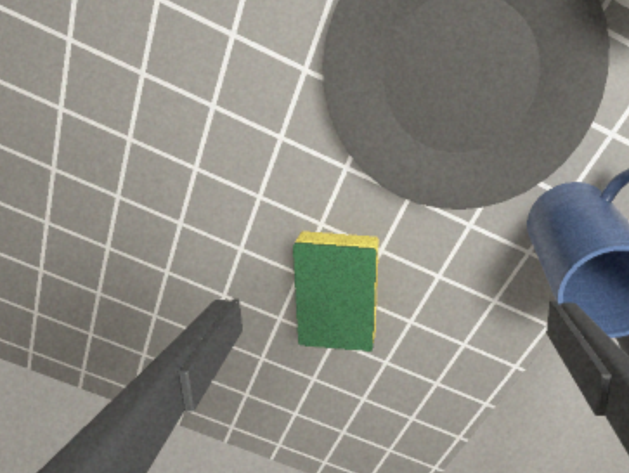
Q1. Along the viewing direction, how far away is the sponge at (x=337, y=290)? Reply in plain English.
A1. Depth: 0.414 m.

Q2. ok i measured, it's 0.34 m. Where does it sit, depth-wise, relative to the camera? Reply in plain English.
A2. The camera is 0.34 m from the sponge at (x=337, y=290).

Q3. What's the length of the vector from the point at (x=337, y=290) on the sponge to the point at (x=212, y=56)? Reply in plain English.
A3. Straight line: 0.174 m.

